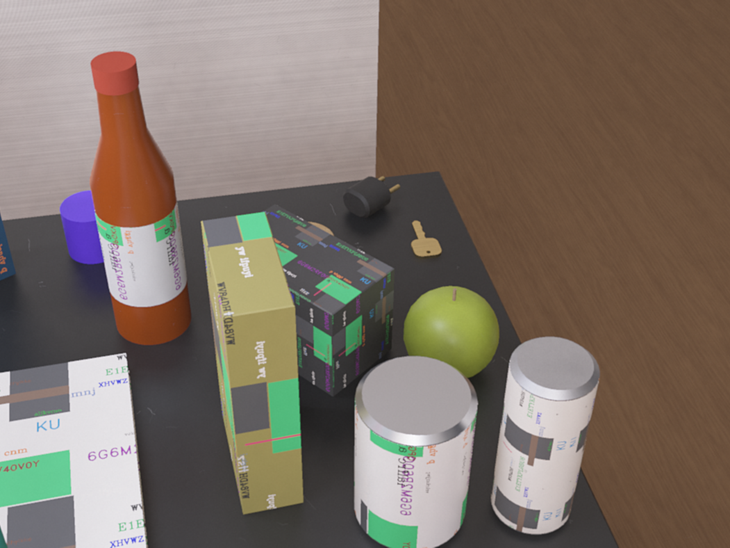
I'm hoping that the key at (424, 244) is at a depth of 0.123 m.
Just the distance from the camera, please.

~0.916 m

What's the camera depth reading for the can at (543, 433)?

~0.617 m

